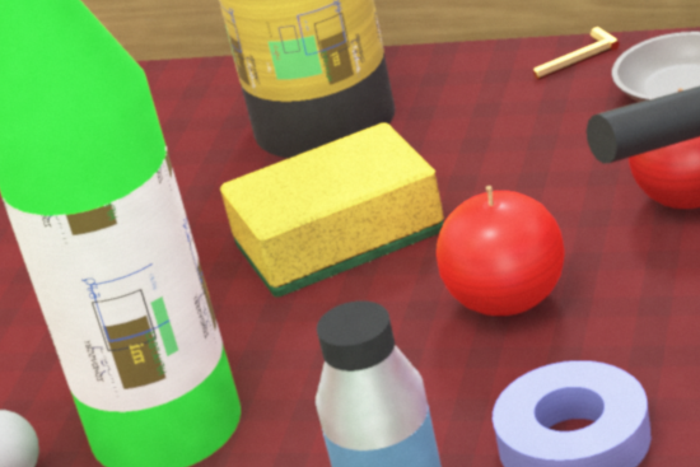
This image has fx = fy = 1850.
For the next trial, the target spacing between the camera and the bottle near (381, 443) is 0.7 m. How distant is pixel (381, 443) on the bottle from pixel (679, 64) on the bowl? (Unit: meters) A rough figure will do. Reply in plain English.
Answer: They're about 0.44 m apart.
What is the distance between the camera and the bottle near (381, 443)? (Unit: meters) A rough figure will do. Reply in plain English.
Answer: 0.75 m from the camera.
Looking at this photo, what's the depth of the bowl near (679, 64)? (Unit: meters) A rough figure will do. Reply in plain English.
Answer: Roughly 1.1 m.
